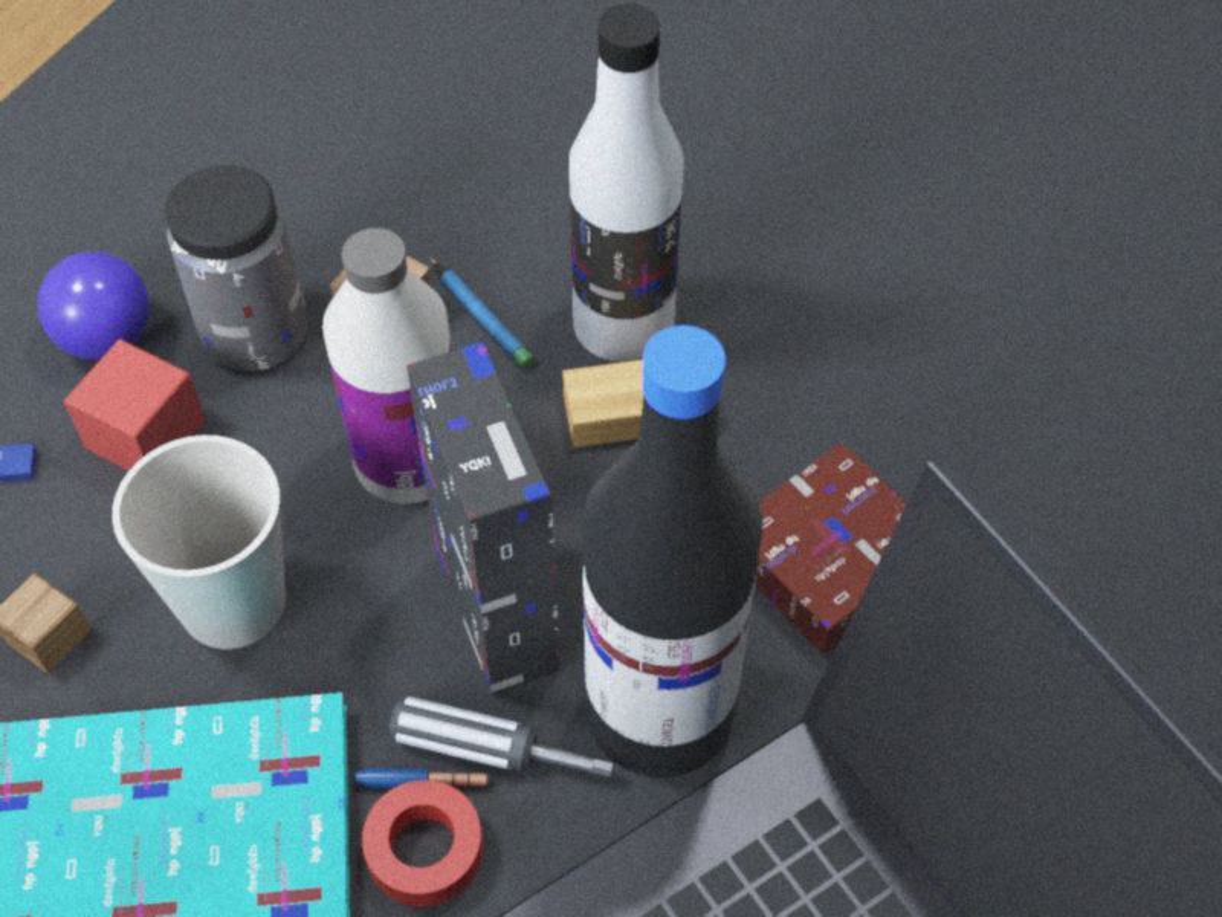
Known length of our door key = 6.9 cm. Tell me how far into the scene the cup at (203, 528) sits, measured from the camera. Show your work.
Real size ≈ 11.1 cm
Edges: (191, 438), (205, 644)
Apparent size = √((205 − 191)² + (644 − 438)²) = 206 px
Focal length ≈ 1710 px
Distance = focal length × real size ÷ apparent size = 1710 × 11.1 ÷ 206 = 92.1 cm
